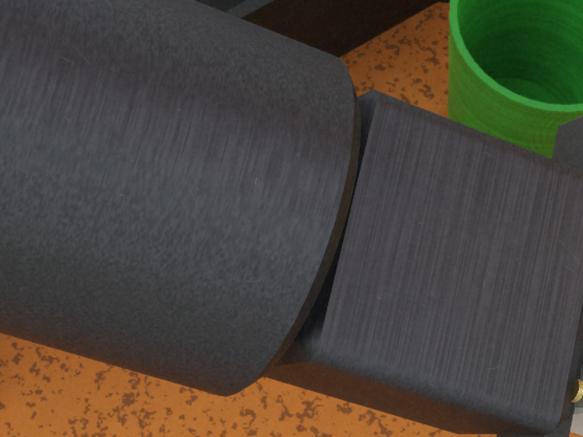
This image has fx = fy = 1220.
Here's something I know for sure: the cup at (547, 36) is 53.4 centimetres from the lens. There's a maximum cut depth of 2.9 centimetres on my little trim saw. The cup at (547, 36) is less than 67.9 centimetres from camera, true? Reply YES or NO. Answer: YES
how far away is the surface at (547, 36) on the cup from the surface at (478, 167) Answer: roughly 30.9 centimetres
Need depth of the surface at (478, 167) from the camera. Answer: roughly 24.2 centimetres
